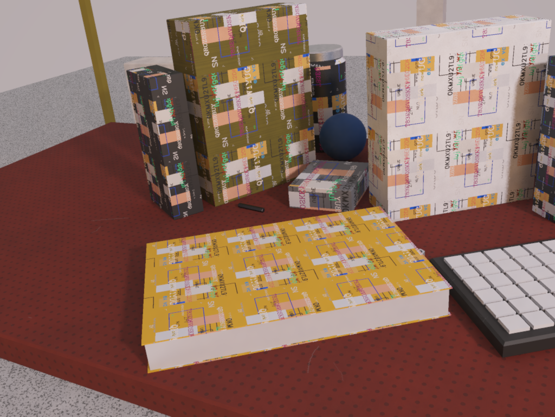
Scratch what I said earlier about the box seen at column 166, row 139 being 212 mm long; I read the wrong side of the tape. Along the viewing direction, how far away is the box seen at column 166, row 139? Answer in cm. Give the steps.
Real span ~ 18.0 cm
Opposite edges: (153, 65), (182, 217)
Apparent span = sqrt((182 - 153)**2 + (217 - 65)**2) = 155 px
Focal length ~ 570 px
Depth = focal length * real span / apparent span = 570 * 18.0 / 155 = 66.2 cm
